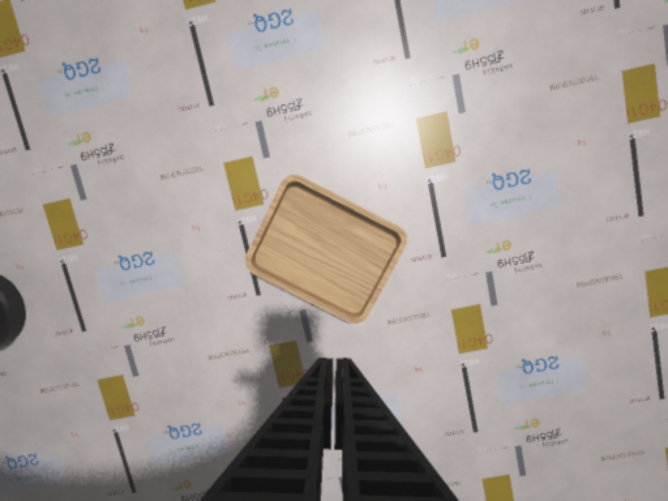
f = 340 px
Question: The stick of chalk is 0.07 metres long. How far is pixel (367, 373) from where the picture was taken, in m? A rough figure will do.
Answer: 0.38 metres

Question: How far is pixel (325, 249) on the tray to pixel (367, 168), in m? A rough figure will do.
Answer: 0.09 metres

